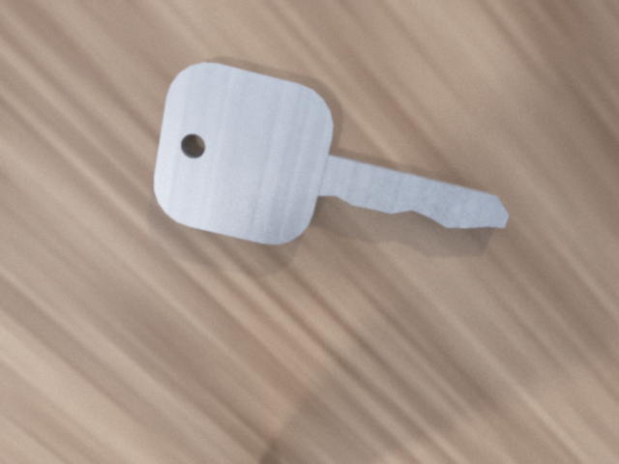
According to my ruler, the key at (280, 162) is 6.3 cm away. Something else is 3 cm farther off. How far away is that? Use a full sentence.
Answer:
It works out to 9.3 cm.
